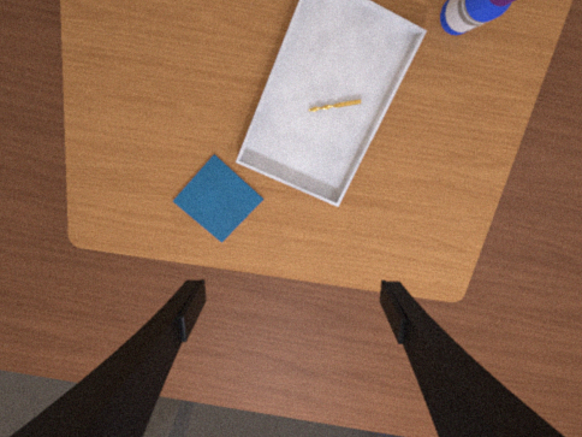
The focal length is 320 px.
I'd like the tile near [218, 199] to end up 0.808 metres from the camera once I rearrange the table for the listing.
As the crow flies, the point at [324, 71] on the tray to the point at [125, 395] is 0.395 metres.
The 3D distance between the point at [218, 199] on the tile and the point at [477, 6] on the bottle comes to 0.363 metres.
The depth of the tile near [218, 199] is 0.447 metres.
